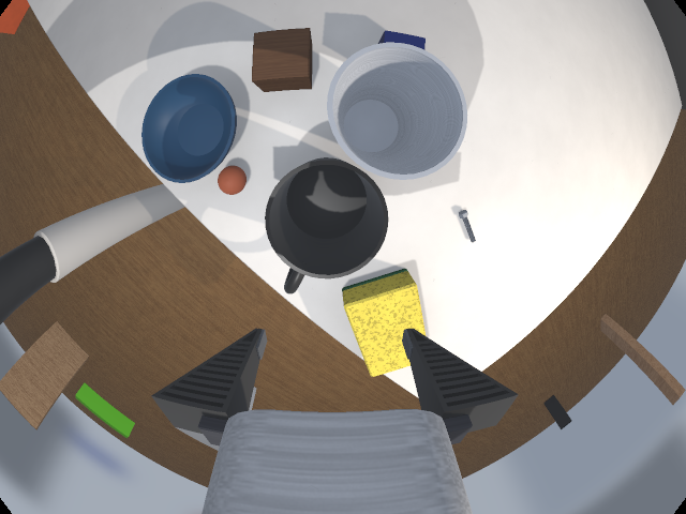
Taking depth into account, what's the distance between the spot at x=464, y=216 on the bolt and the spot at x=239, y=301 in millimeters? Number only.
1190

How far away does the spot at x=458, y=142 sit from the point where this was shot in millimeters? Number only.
129

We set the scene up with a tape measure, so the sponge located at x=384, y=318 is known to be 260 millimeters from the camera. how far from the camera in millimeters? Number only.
260

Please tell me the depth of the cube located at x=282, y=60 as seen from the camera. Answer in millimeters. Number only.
156

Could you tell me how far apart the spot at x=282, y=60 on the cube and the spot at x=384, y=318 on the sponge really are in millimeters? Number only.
253

